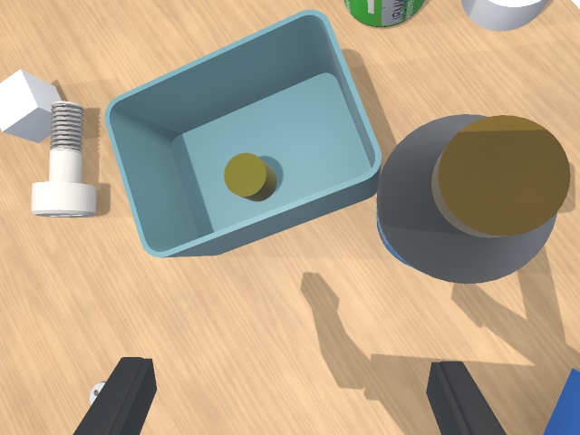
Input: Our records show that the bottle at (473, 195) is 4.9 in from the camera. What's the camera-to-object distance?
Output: 4.9 in
